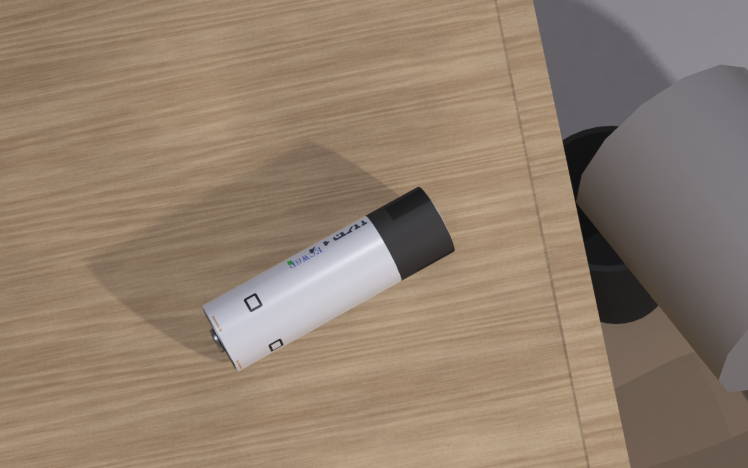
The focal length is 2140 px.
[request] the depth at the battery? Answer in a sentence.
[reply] I'd estimate 59 centimeters.
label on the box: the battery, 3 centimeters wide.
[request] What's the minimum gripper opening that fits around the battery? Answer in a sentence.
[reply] No need to estimate: it's 3 centimeters.
